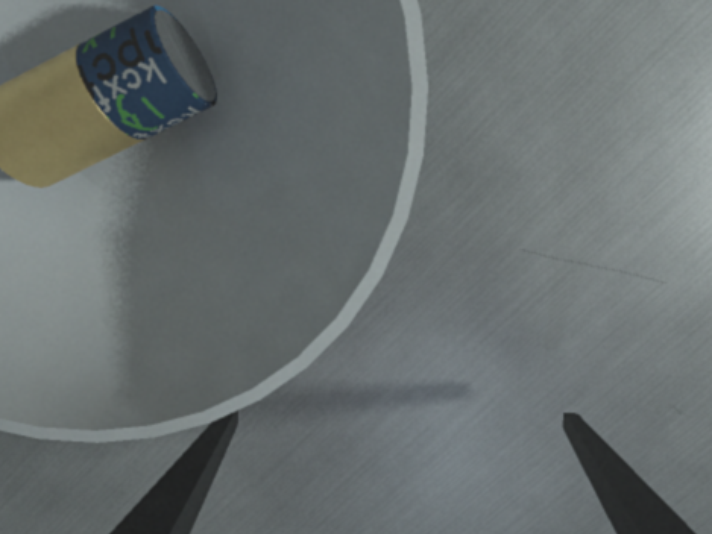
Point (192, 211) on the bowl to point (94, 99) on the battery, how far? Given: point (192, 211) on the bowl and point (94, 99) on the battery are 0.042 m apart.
0.042 m
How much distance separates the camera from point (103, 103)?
The camera is 0.132 m from point (103, 103).
